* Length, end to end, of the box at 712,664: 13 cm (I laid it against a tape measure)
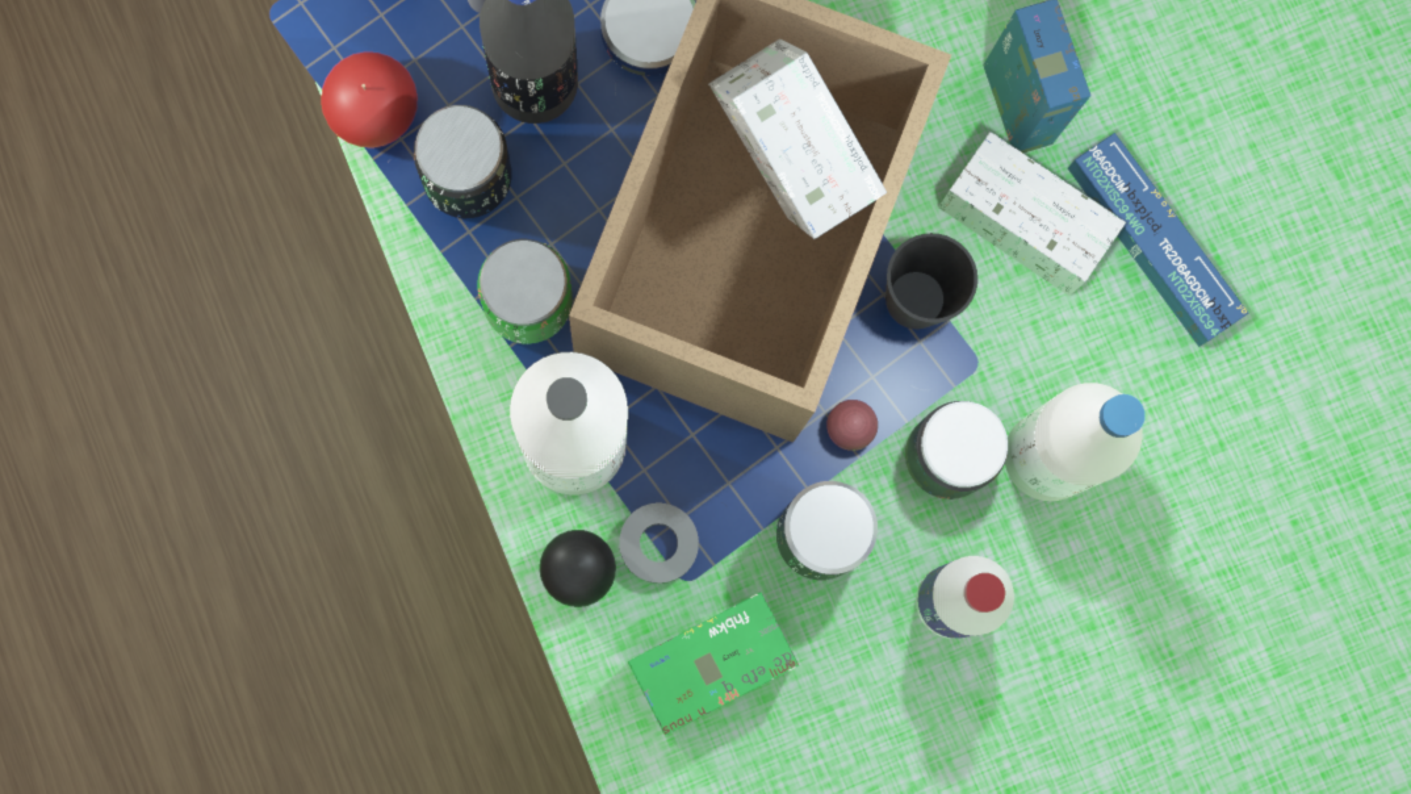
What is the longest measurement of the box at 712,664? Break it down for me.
Real span = 13.0 cm (given)
No estimate is needed, so the answer is 13.0 cm.
